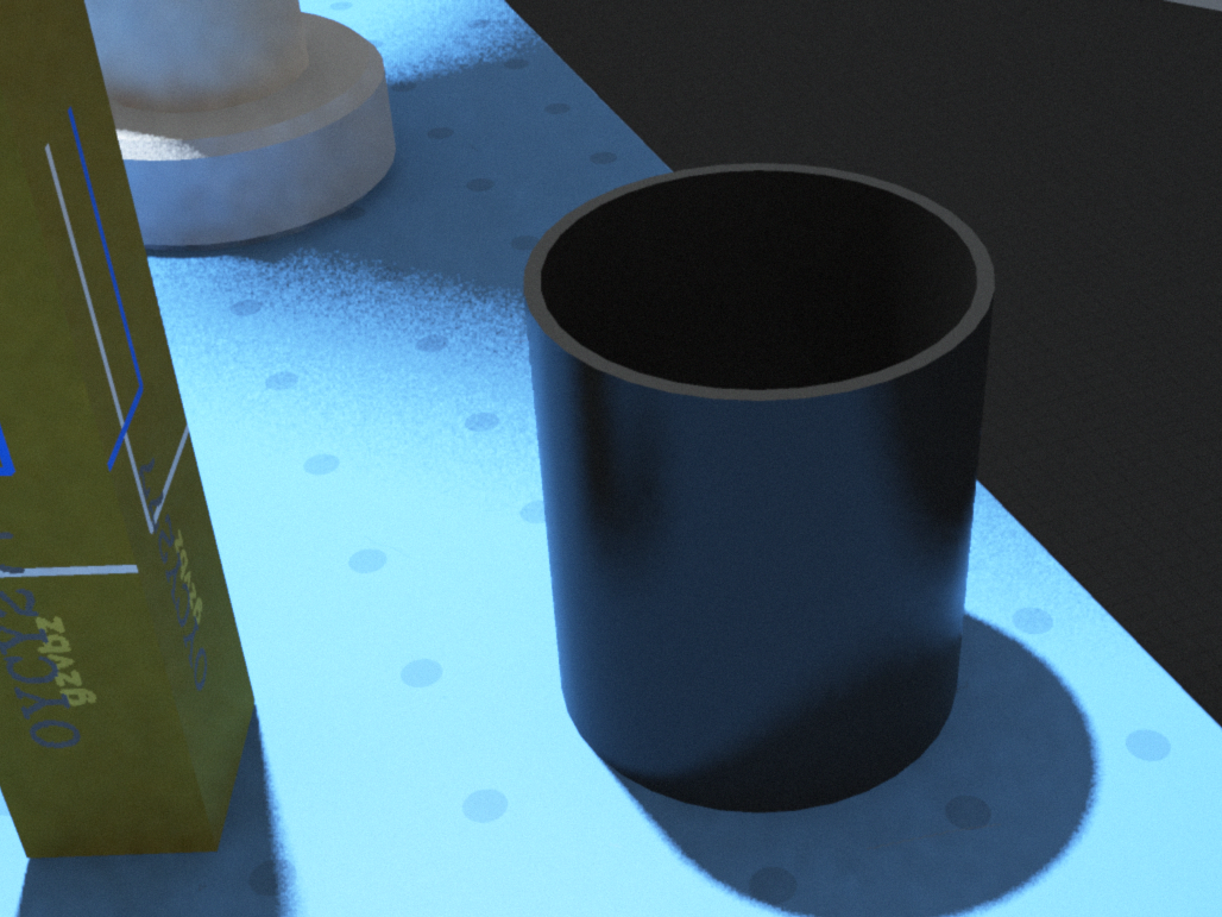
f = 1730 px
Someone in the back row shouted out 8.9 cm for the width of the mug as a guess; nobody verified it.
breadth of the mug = 7.8 cm
